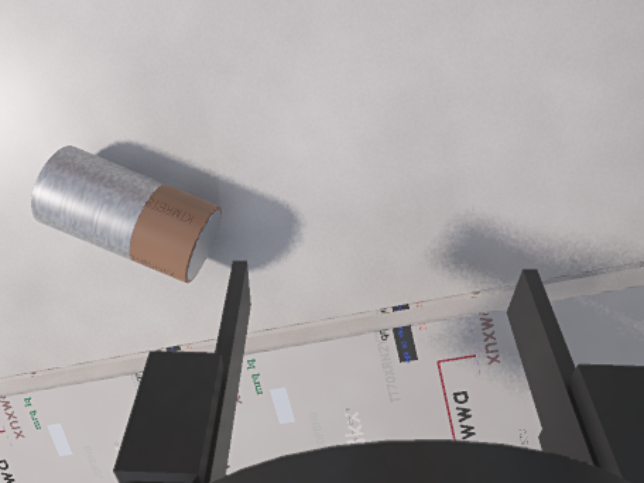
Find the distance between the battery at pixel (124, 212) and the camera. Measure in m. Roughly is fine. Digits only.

0.16

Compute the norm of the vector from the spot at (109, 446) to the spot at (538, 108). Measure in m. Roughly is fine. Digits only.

0.18

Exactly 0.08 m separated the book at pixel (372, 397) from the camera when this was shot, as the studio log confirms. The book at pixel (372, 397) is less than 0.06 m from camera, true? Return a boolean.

false

